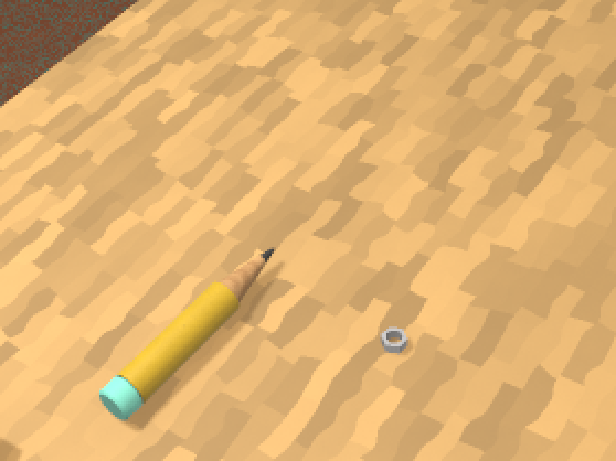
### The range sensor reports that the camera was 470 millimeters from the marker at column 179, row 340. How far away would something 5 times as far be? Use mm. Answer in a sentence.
That comes to 2350 millimeters.

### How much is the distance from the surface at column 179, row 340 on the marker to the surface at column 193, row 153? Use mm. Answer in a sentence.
The Euclidean distance from the surface at column 179, row 340 on the marker to the surface at column 193, row 153 measures 162 millimeters.

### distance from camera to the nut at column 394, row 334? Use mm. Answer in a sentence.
In camera coordinates, the nut at column 394, row 334 has a depth of 482 millimeters.

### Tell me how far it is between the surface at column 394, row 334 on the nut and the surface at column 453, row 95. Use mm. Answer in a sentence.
The Euclidean distance from the surface at column 394, row 334 on the nut to the surface at column 453, row 95 measures 194 millimeters.

